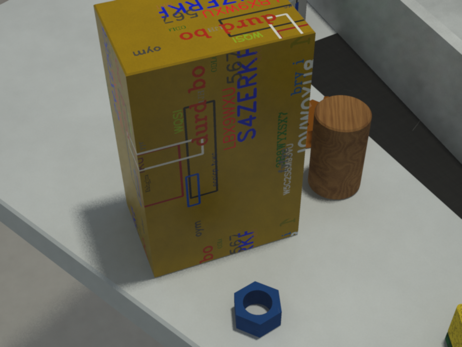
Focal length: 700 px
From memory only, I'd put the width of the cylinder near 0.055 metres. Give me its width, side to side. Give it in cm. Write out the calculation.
Distance ≈ 44.6 cm
Endpoints: (311, 144), (365, 150)
Size in pixels = sqrt((365 - 311)^2 + (150 - 144)^2) = 54 px
Actual size = distance * size in pixels / focal length = 44.6 * 54 / 700 = 3.4 cm
